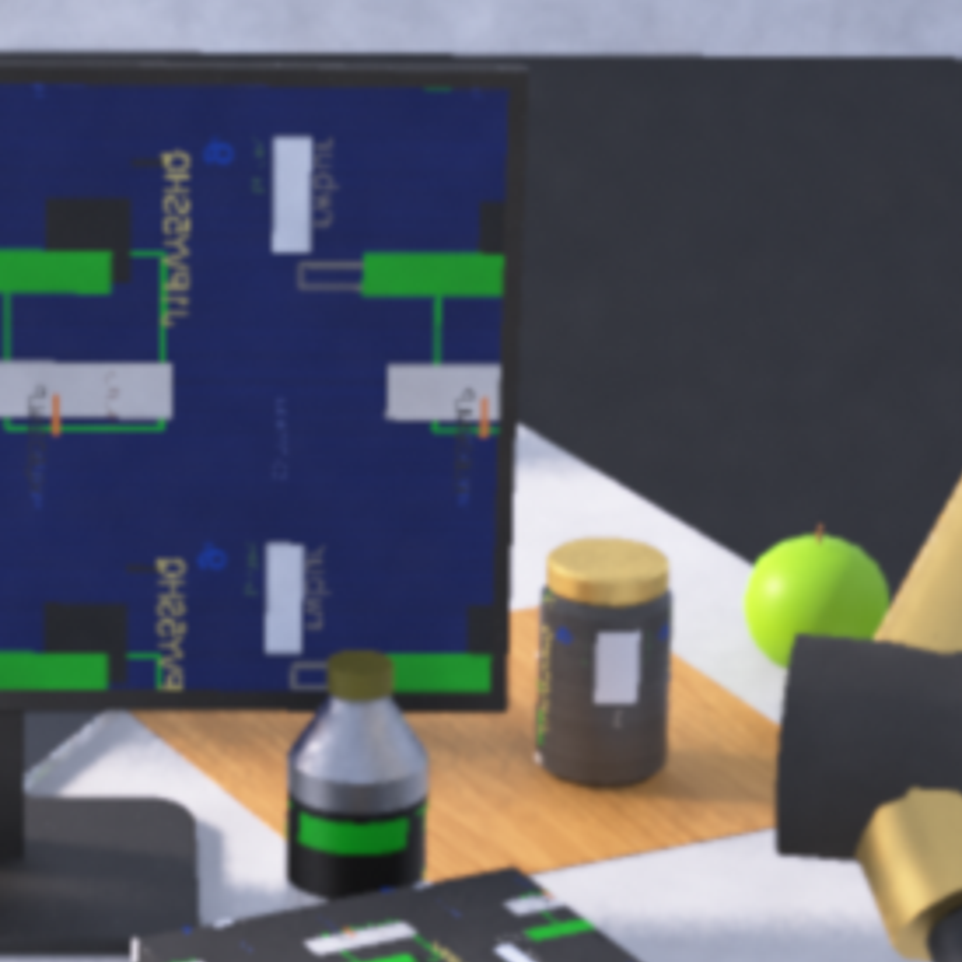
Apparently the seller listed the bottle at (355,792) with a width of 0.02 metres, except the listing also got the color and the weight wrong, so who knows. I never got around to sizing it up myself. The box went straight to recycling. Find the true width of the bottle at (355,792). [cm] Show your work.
Depth ~ 282.7 cm
Edge pixels: (287, 778), (423, 783)
Apparent size = sqrt((423 - 287)**2 + (783 - 778)**2) = 136 px
Focal length ~ 6240 px
Physical size = depth * apparent size / focal length = 282.7 * 136 / 6240 = 6.2 cm
